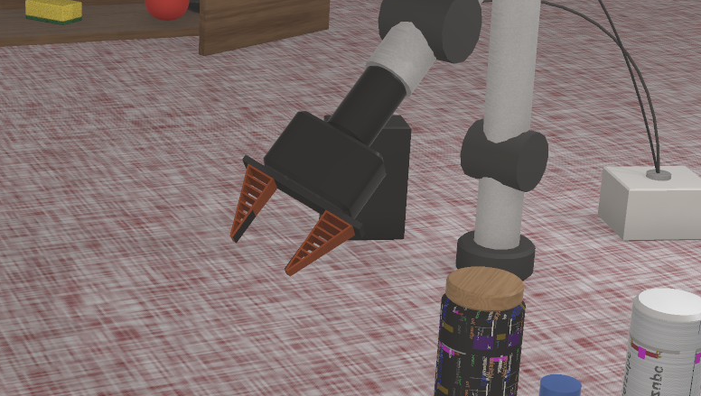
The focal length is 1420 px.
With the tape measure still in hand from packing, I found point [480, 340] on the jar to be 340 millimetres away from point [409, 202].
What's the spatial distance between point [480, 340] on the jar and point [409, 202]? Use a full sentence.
The straight-line distance between point [480, 340] on the jar and point [409, 202] is 340 millimetres.
